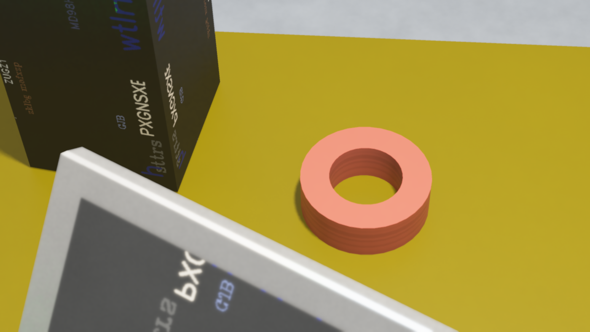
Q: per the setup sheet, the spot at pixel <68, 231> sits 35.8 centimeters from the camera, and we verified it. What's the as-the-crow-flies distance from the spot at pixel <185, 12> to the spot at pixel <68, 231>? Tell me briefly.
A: I get 26.8 centimeters.
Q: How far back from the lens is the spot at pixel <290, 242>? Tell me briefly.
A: The depth is 62.5 centimeters.
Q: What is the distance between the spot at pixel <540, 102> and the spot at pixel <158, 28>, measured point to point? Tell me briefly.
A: 26.1 centimeters
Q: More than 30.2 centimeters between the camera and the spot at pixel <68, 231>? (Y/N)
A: Y
